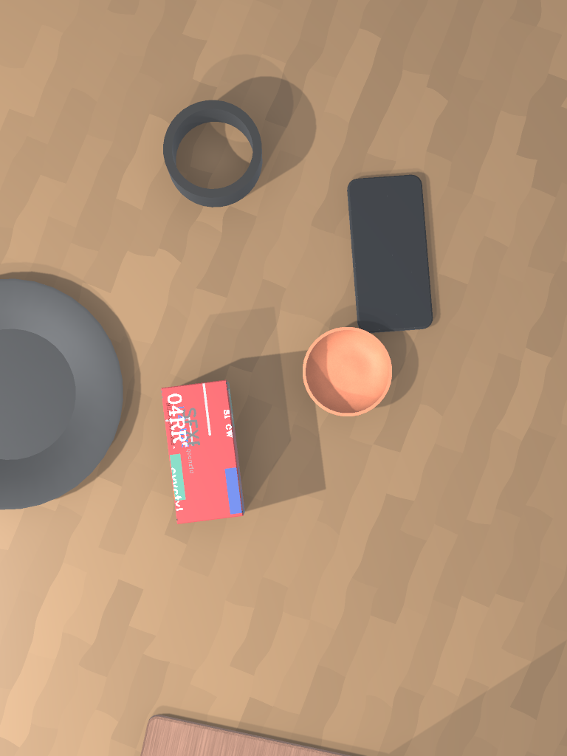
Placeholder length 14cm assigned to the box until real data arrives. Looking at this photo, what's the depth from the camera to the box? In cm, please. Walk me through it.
Real size: about 12.3 cm
Edges: (194, 384), (211, 519)
Size in the image = sqrt((211 - 194)^2 + (519 - 384)^2) = 136 px
Focal length: about 1270 px
Distance from the camera = focal length * real size / size in the image = 1270 * 12.3 / 136 = 114.9 cm
